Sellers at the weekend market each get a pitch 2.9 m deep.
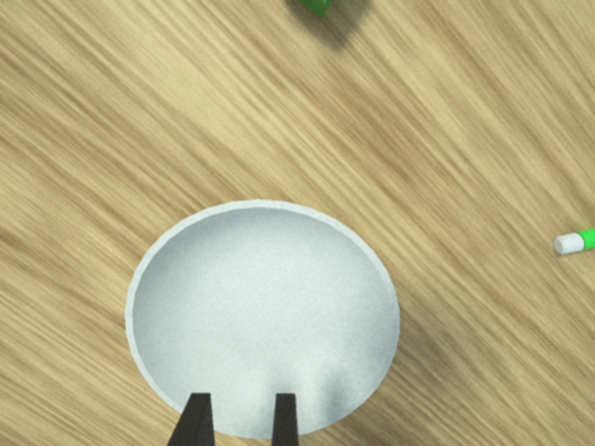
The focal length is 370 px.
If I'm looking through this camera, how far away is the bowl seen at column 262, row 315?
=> It's about 0.182 m away.
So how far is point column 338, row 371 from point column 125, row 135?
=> Somewhere around 0.147 m.
